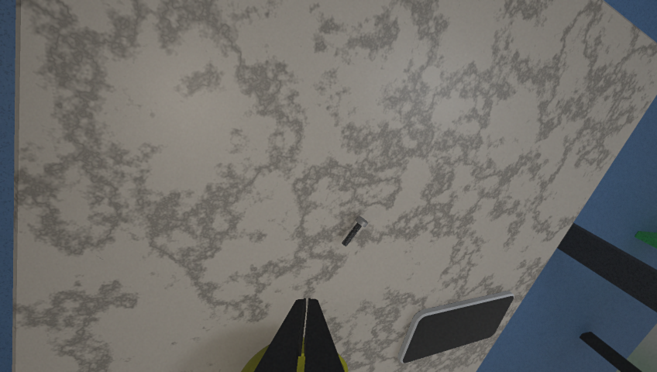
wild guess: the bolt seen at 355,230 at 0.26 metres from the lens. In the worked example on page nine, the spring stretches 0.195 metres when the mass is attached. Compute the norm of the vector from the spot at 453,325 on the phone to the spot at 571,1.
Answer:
0.325 metres
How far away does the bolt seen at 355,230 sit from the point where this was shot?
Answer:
0.267 metres
